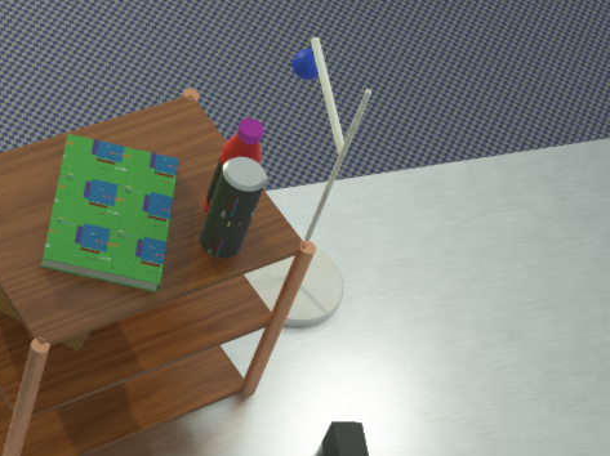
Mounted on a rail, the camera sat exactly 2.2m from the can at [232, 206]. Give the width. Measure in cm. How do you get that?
Depth ≈ 220.0 cm (given)
Edge pixels: (212, 200), (252, 214)
Size in pixels = √((252 − 212)² + (214 − 200)²) = 42 px
Focal length ≈ 1880 px
Actual size = depth × size in pixels / focal length = 220.0 × 42 / 1880 = 4.9 cm
